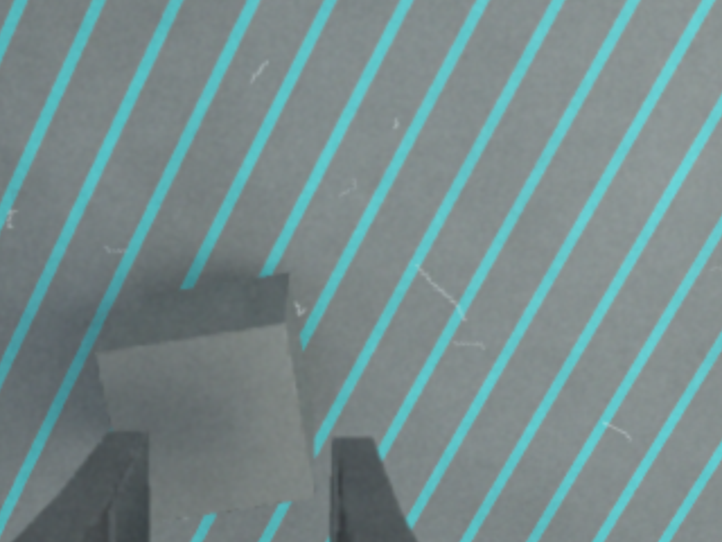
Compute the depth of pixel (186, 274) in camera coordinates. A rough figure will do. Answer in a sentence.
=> The depth is 7 inches.
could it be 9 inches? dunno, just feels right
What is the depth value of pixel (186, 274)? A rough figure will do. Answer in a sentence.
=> The camera is 7 inches from pixel (186, 274).
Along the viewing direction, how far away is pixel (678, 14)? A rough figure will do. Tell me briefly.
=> About 6 inches.
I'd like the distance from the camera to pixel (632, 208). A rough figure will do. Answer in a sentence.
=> Pixel (632, 208) sits about 7 inches away.
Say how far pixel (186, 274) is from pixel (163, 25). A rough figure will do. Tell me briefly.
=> Looks like 2 inches.
